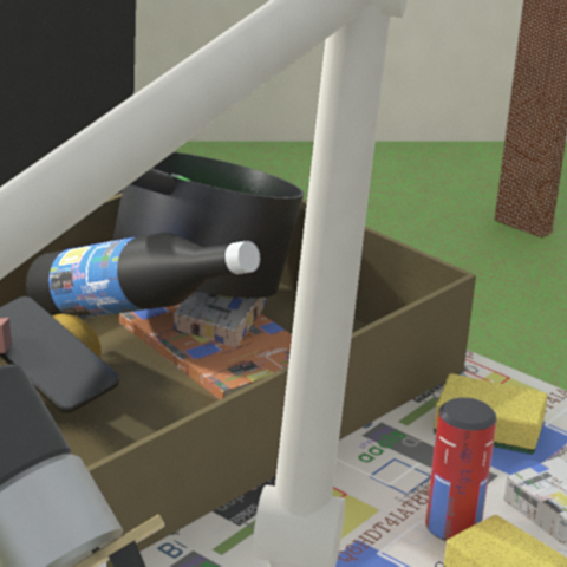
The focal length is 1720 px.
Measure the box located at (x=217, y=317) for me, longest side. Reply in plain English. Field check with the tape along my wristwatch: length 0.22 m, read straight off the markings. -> close to 0.09 m
